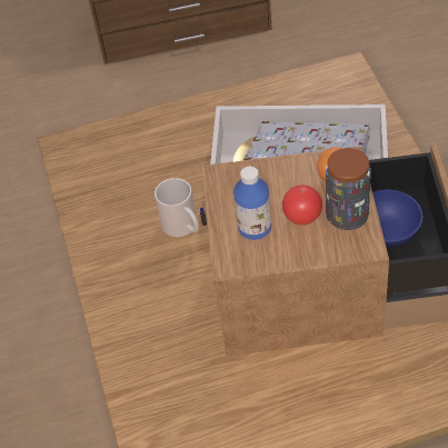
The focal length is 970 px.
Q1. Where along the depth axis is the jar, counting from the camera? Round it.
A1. It's 1.6 m away.

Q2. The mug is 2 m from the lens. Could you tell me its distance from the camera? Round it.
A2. It's 2 m, as stated.

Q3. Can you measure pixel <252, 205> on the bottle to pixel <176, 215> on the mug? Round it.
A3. It comes to 0.4 m.

